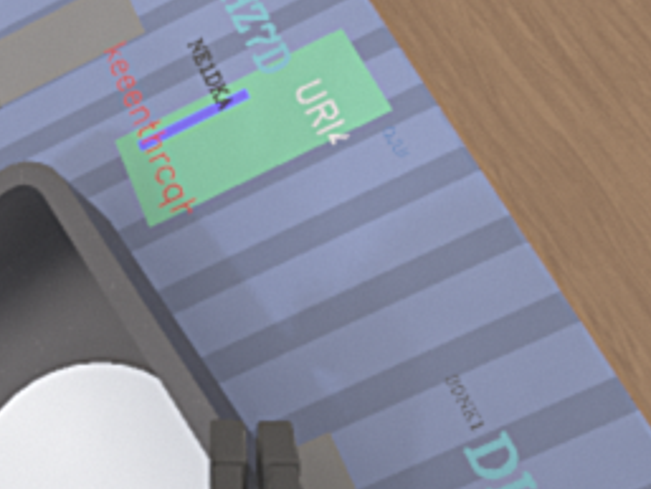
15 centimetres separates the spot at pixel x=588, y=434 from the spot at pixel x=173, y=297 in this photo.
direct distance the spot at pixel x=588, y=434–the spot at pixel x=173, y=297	15 centimetres
